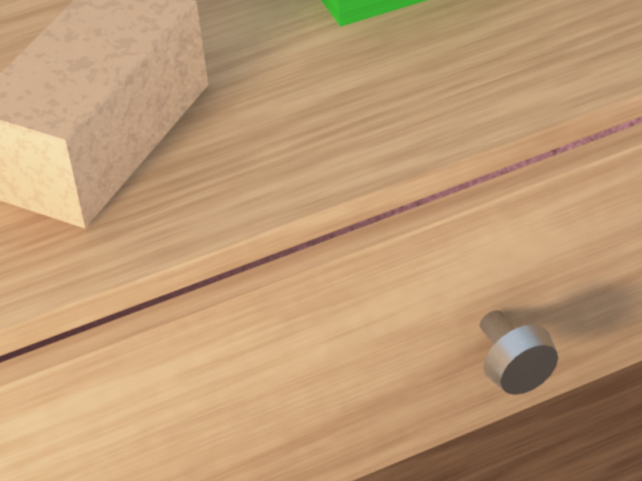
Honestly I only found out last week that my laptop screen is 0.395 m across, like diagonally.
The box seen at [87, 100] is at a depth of 0.557 m.
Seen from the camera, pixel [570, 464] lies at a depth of 0.818 m.
